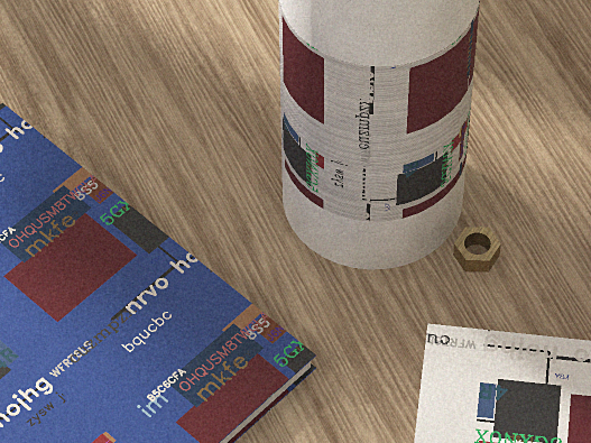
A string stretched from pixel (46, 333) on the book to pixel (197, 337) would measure 2.8 in.
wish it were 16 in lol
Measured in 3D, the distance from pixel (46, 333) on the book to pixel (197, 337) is 2.8 in.
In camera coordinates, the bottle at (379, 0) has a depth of 39.5 in.
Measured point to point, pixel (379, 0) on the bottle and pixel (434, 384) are 7.4 in apart.
